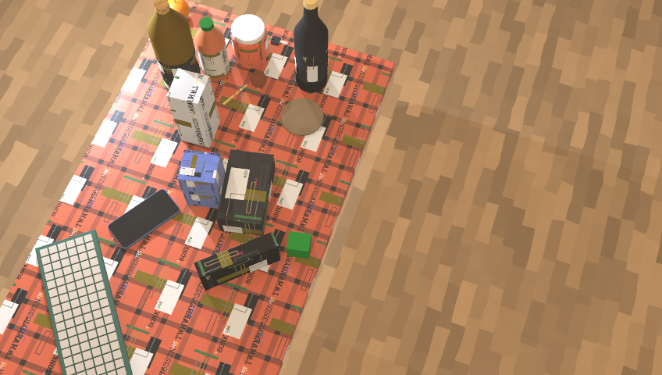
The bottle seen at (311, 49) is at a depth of 1.66 metres.
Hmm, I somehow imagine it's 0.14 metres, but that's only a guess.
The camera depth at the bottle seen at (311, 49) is 1.66 metres.
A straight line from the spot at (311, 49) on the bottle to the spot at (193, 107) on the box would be 0.28 metres long.
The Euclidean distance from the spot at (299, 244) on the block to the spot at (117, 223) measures 0.41 metres.
